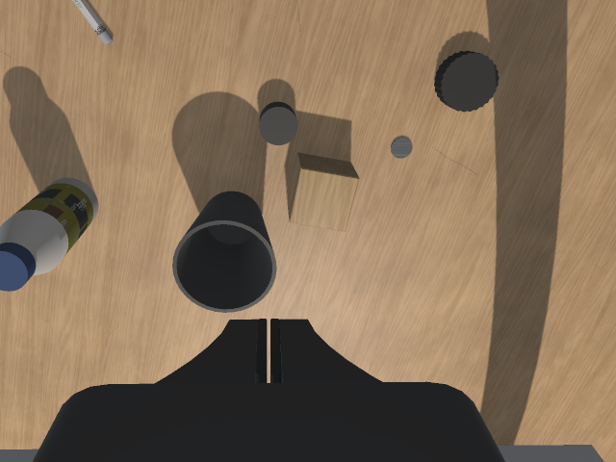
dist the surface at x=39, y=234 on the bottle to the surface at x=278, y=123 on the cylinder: 193 mm
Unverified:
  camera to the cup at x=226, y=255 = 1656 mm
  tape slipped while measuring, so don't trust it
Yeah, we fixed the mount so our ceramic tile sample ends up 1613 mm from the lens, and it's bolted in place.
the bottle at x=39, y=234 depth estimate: 346 mm
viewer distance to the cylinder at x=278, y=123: 403 mm
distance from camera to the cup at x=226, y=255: 447 mm
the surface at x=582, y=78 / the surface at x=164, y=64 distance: 336 mm
